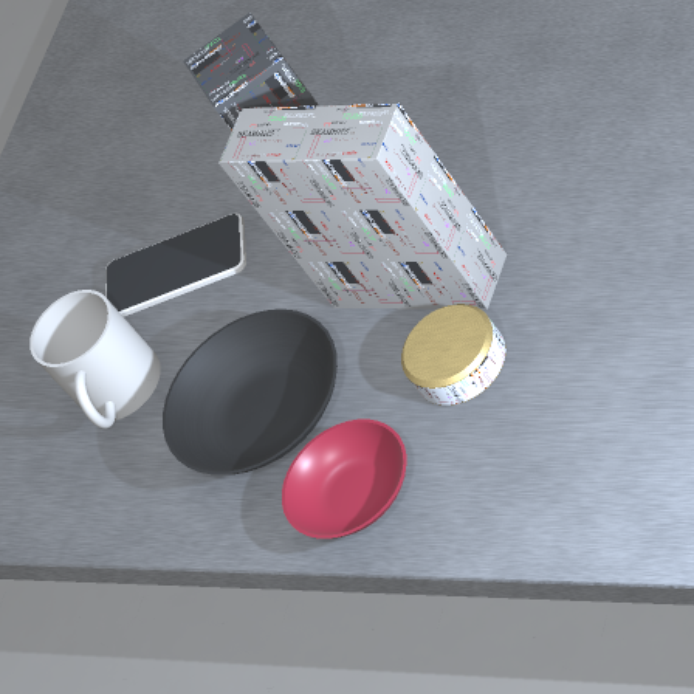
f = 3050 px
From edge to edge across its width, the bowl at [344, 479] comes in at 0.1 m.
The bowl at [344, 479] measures 0.1 m across.
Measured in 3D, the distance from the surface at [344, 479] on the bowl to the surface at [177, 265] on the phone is 0.3 m.
